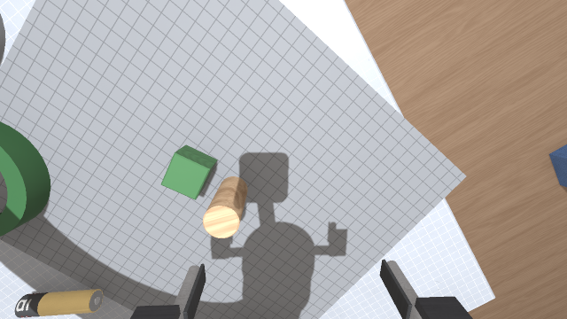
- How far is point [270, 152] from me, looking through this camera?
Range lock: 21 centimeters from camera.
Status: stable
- 21 centimeters.
